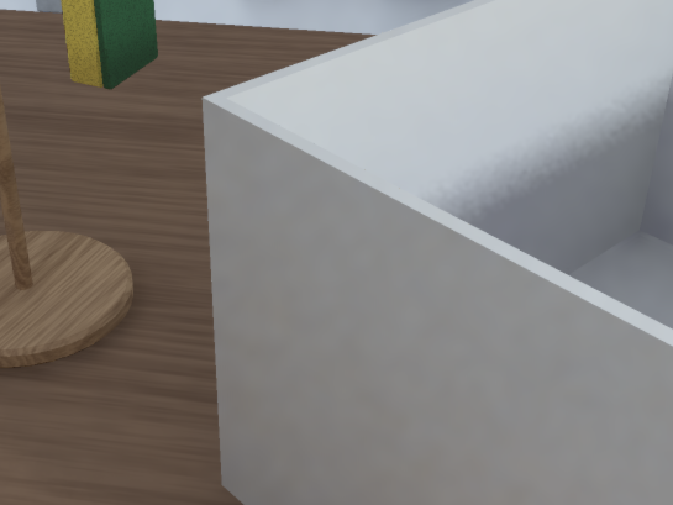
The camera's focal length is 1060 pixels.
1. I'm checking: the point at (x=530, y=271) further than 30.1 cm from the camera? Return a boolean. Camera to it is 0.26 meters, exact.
false
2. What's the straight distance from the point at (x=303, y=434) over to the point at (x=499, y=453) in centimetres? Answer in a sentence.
It comes to 9.5 cm.
